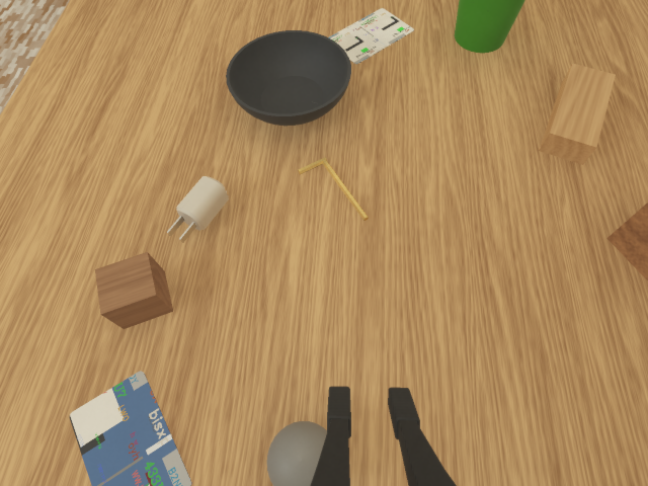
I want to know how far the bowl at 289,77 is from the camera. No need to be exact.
0.43 metres
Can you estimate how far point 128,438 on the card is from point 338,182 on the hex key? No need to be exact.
0.25 metres
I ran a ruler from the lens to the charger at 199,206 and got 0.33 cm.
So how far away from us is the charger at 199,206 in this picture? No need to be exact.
About 0.33 metres, going by the photo. Is 0.33 cm a typo?
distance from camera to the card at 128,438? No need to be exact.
0.28 metres
